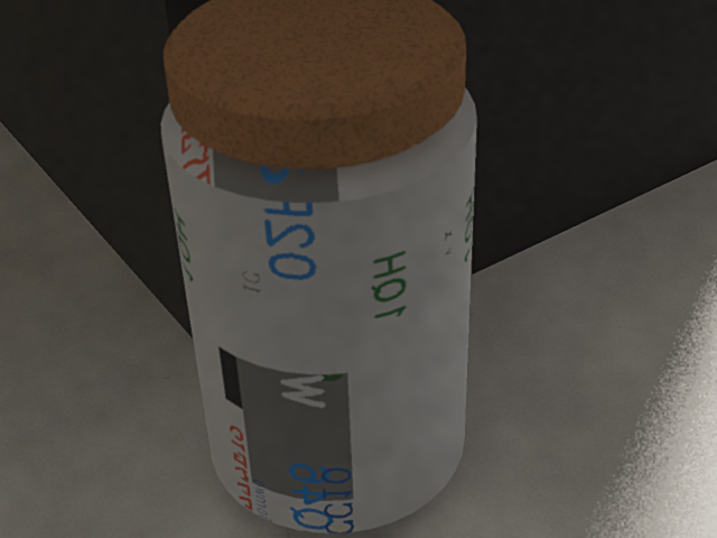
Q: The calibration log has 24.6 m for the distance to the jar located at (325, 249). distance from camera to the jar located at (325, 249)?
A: 24.6 m can't be right. It looks like about 24.6 centimeters.
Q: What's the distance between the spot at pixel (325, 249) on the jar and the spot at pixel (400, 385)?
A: Roughly 4.7 centimeters
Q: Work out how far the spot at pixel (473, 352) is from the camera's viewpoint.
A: Roughly 36.6 centimeters
